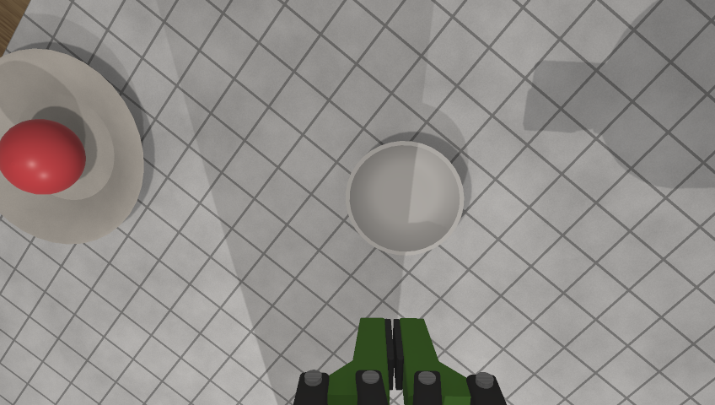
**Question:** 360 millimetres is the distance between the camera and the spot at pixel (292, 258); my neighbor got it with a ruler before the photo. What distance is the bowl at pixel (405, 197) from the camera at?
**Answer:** 333 millimetres.

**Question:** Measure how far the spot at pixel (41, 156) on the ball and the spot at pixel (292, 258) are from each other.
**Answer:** 173 millimetres.

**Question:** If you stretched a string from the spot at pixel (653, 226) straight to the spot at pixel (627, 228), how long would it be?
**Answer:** 15 millimetres.

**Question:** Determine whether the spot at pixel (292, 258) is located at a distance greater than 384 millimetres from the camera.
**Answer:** No.

